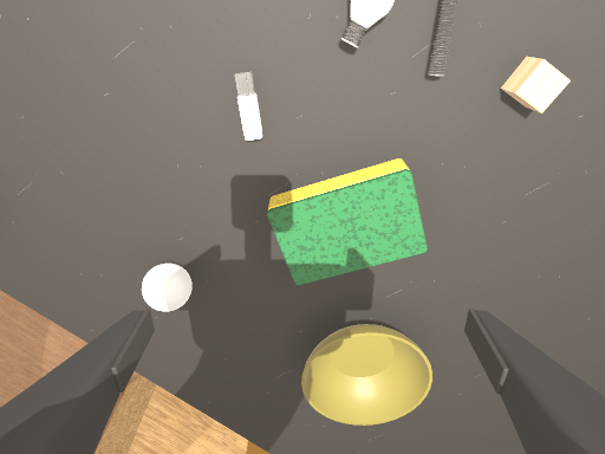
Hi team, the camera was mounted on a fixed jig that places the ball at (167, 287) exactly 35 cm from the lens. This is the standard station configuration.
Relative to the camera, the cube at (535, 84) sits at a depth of 28.1 cm.
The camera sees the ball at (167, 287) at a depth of 35 cm.
